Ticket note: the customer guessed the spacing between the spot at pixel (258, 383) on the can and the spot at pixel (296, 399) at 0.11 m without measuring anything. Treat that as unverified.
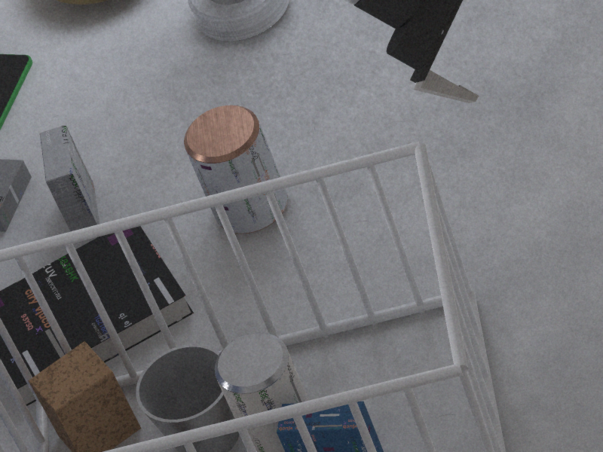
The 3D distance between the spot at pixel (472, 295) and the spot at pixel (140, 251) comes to 0.34 m.
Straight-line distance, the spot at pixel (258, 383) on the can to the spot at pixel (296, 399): 0.05 m.
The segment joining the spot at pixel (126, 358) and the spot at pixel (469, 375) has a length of 0.39 m.
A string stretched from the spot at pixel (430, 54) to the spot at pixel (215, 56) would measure 0.51 m.
